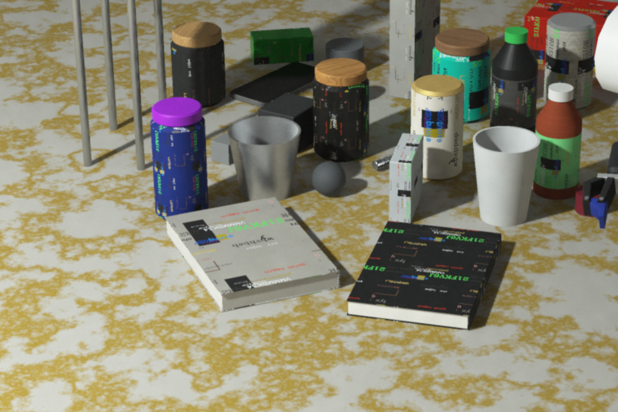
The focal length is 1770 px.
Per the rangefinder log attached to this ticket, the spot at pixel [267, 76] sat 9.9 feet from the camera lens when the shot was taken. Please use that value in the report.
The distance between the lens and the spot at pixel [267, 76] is 9.9 feet.
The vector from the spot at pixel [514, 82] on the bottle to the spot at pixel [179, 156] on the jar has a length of 1.9 feet.
